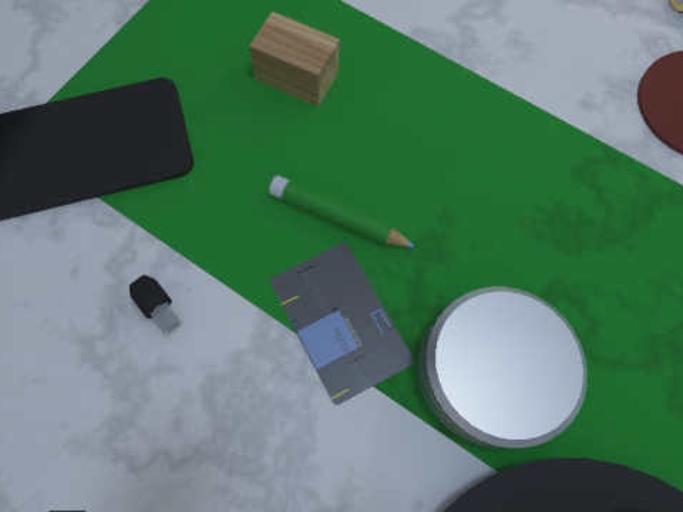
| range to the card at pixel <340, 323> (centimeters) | 32.9 |
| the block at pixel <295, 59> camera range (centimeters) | 35 |
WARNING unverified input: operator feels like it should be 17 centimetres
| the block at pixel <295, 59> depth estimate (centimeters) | 35 |
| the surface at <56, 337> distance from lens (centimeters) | 32 |
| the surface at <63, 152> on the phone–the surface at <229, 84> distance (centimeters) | 12 |
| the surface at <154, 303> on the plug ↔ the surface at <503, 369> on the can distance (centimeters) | 19.7 |
